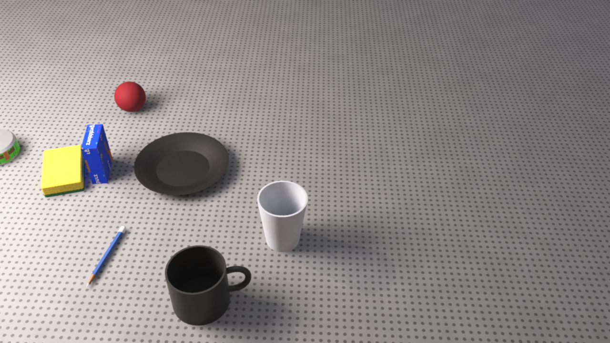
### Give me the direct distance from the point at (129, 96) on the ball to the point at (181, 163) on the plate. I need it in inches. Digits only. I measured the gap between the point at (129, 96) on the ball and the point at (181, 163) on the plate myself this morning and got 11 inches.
11

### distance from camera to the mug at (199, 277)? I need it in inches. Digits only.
48.4

